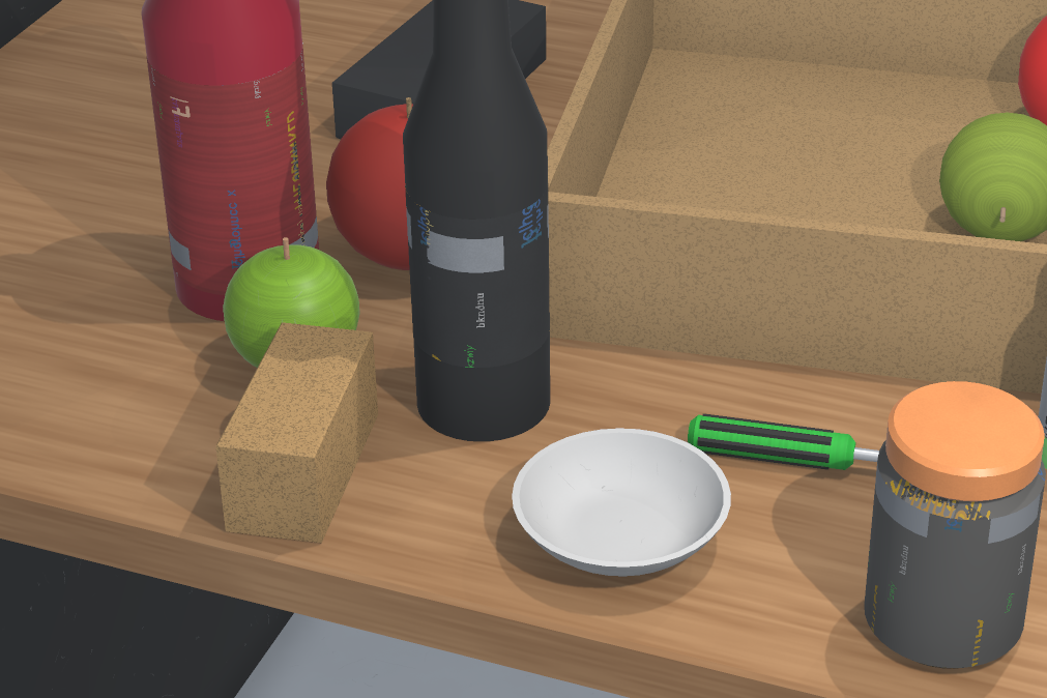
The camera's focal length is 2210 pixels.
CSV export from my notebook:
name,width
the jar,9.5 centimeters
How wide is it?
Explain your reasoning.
Real span = 9.5 cm, as given
Answer: 9.5 cm
